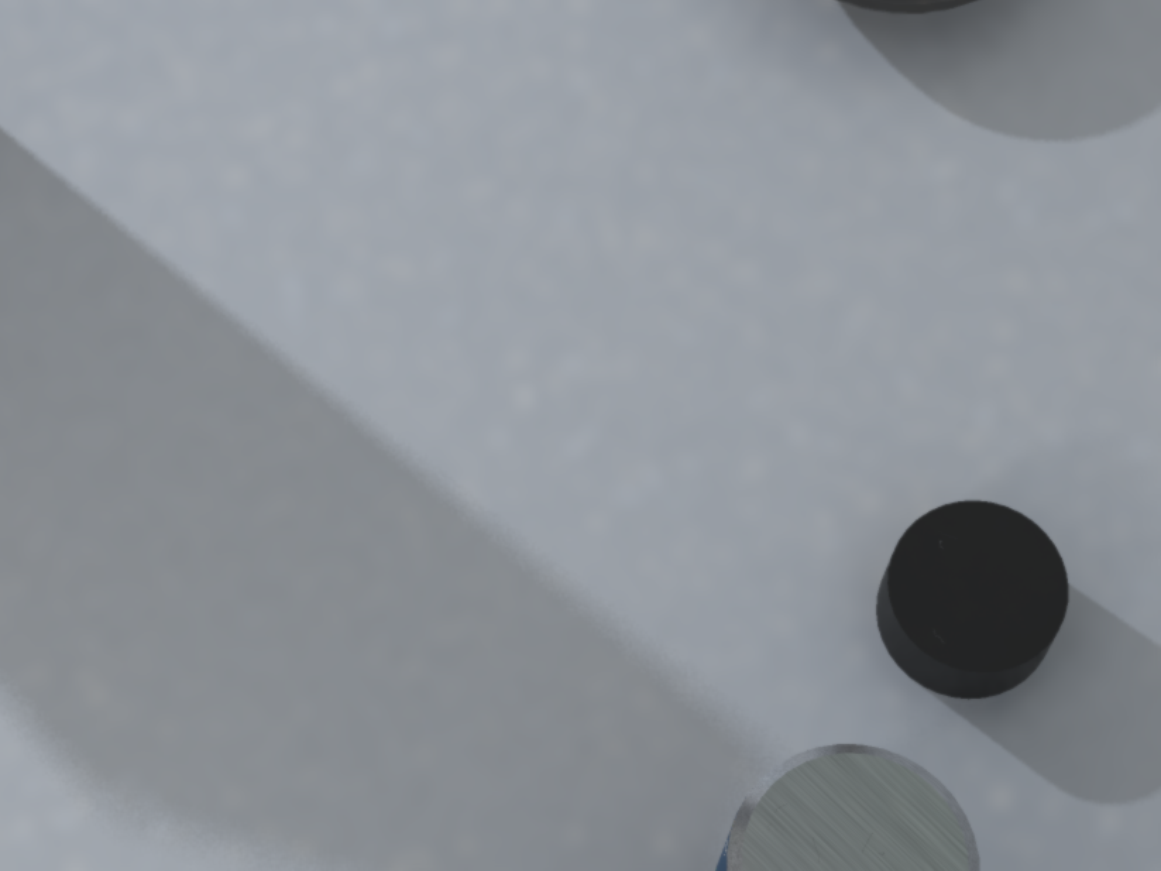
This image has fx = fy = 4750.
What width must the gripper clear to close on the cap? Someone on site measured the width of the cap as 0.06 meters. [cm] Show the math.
Real size ≈ 6.0 cm (given)
So the width is 6.0 cm.
